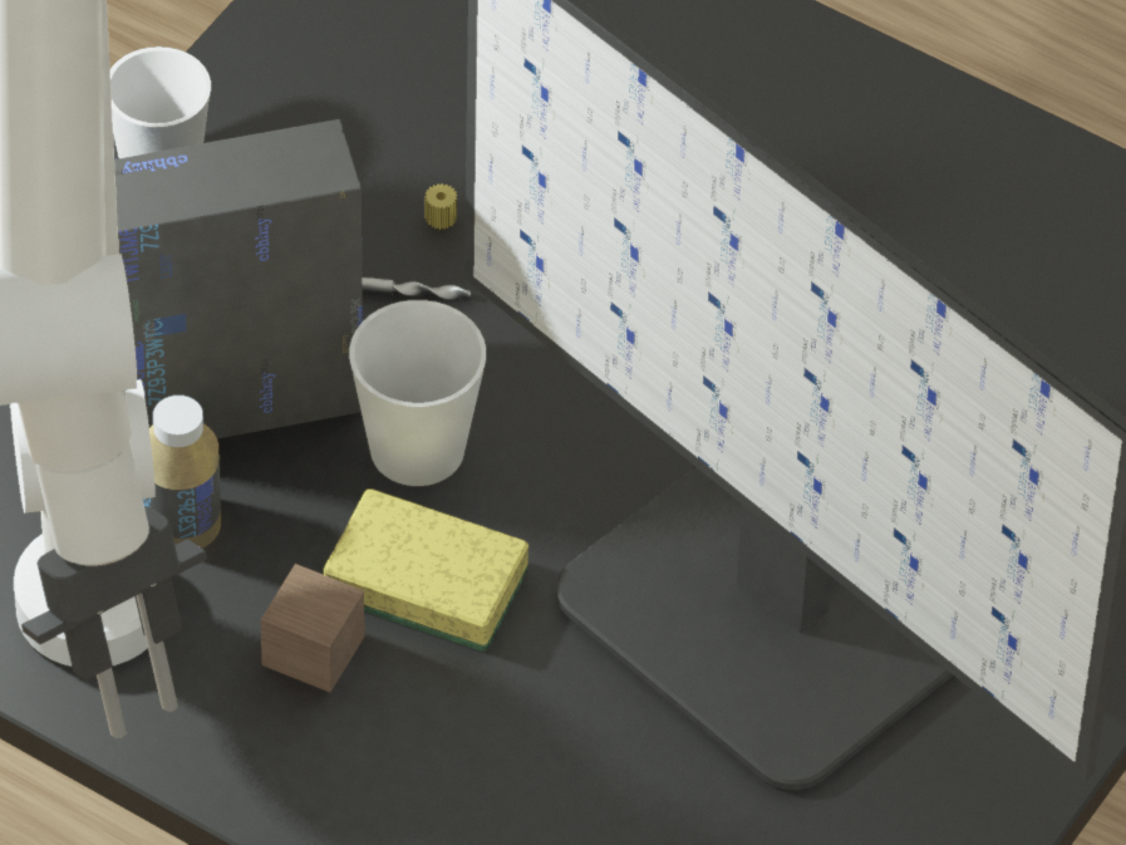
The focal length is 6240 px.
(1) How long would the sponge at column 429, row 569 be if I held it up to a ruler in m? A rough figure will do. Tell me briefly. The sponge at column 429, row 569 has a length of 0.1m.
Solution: It's 0.1m, as stated.
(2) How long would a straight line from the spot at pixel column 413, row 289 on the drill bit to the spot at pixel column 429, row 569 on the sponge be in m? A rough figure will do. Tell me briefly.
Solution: 0.2m
